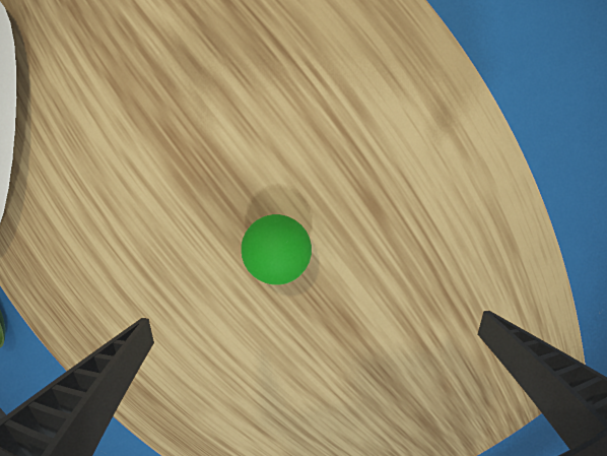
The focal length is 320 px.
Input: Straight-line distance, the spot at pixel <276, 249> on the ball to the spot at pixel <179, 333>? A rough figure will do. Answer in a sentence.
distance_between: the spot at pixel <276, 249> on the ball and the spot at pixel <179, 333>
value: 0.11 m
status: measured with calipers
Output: The direct distance between the spot at pixel <276, 249> on the ball and the spot at pixel <179, 333> works out to 0.11 m.
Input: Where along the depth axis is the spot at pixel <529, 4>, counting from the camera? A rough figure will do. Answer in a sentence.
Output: The camera sees the spot at pixel <529, 4> at a depth of 0.13 m.
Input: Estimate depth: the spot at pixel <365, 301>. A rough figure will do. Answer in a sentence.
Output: The spot at pixel <365, 301> sits 0.19 m from the camera.
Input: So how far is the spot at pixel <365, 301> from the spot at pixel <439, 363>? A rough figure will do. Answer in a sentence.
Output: Taking depth into account, the spot at pixel <365, 301> and the spot at pixel <439, 363> are 0.08 m apart.
